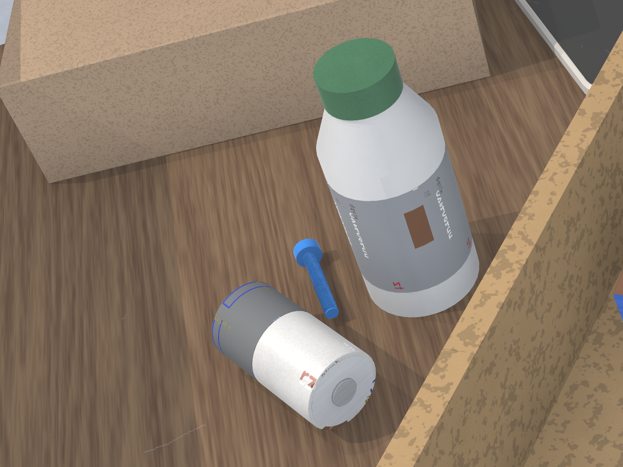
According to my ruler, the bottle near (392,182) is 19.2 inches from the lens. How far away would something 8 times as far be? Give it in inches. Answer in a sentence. It works out to 153.6 inches.
